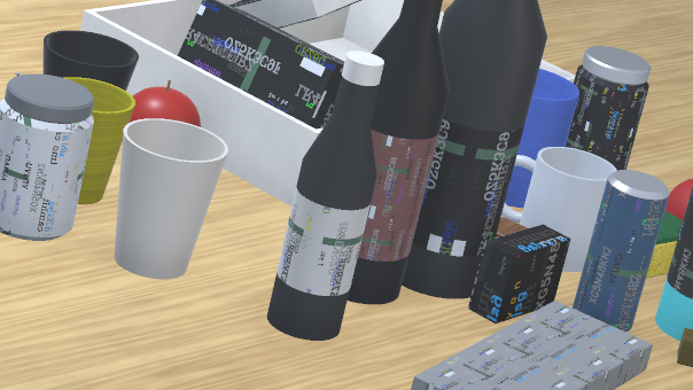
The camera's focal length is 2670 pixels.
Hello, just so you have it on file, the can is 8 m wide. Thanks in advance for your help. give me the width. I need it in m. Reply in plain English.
About 0.05 m, going by the photo. Is 8 m a typo?
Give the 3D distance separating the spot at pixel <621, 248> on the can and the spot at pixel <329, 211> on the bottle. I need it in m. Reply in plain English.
About 0.28 m.
